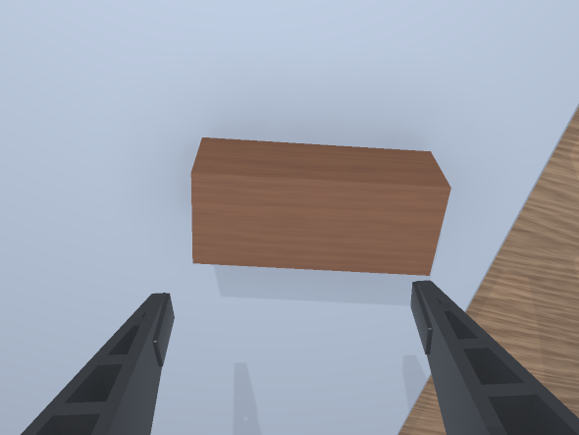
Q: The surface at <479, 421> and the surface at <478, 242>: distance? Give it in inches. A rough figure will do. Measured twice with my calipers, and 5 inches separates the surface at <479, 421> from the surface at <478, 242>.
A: 5 inches.
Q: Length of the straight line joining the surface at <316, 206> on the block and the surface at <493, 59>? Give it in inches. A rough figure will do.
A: 3 inches.
